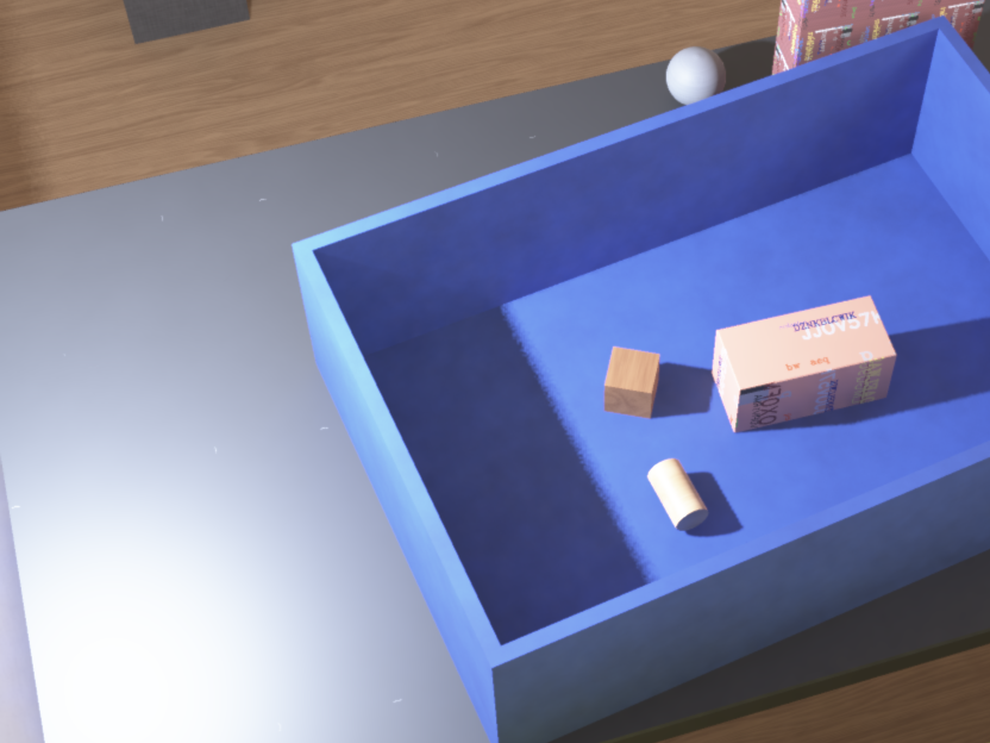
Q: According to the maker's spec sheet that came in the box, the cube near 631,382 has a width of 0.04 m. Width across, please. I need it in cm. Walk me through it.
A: Real span = 4.0 cm (from the question)
So the width is 4.0 cm.
